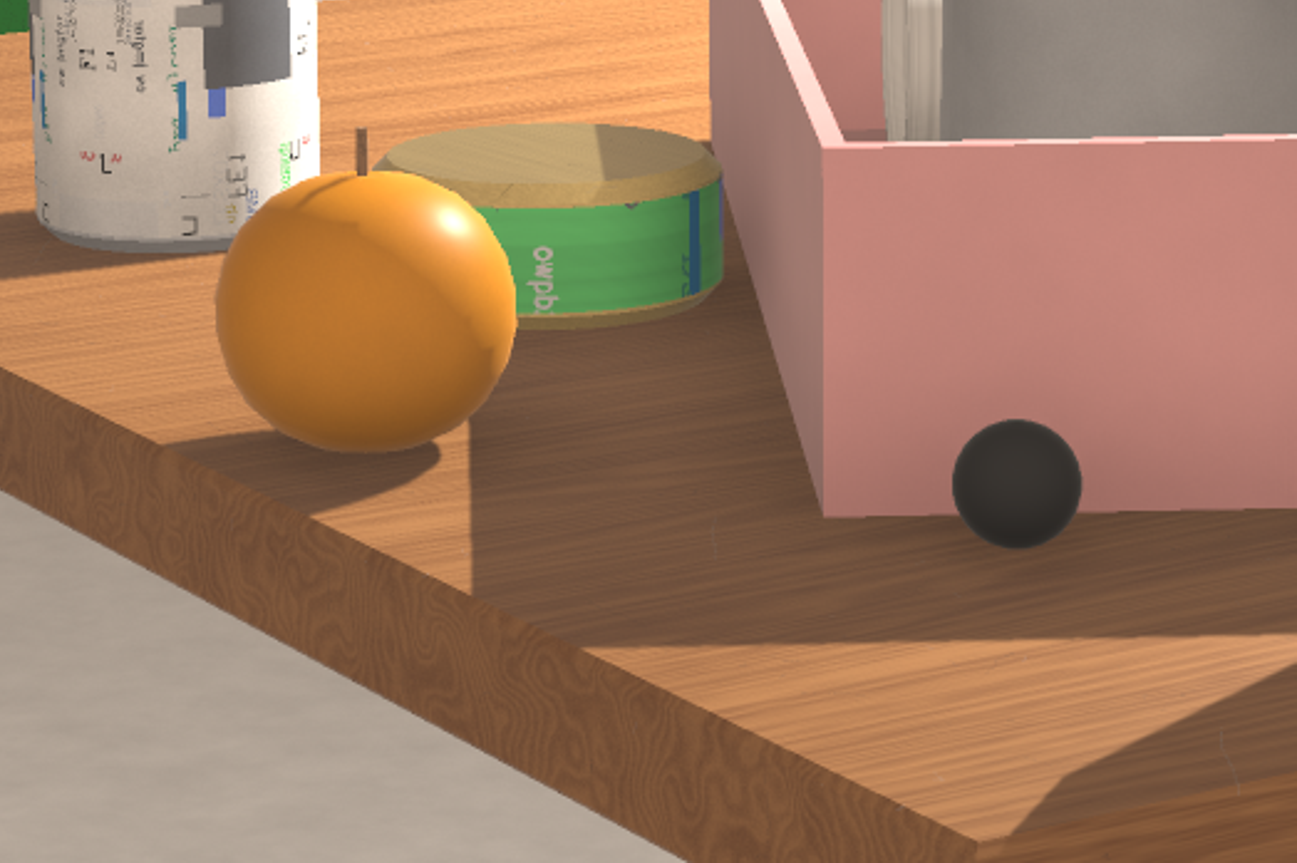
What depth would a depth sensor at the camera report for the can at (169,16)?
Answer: 115.8 cm.
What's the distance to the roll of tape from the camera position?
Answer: 106.1 cm.
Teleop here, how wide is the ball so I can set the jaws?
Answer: 2.4 cm.
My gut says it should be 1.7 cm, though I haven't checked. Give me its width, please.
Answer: 2.4 cm.
